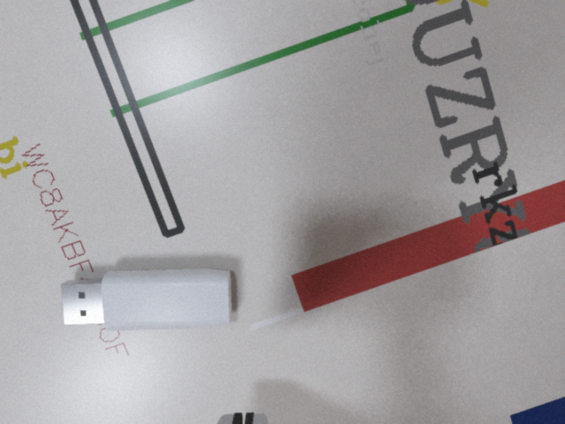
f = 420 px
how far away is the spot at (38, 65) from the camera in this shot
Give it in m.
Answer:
about 0.116 metres
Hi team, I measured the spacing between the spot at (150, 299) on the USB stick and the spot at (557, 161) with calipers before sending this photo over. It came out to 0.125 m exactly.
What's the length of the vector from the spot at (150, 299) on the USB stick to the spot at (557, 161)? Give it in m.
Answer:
0.125 metres
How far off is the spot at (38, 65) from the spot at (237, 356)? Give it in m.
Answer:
about 0.101 metres
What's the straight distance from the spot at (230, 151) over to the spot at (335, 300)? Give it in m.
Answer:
about 0.055 metres
